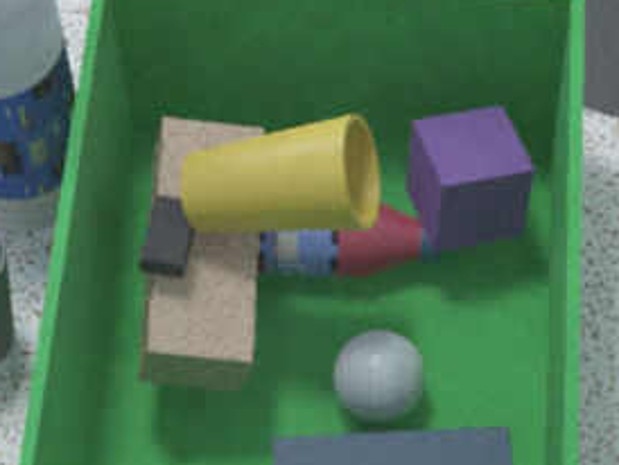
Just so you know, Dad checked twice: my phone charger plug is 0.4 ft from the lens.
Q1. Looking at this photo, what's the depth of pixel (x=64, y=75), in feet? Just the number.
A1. 4.4

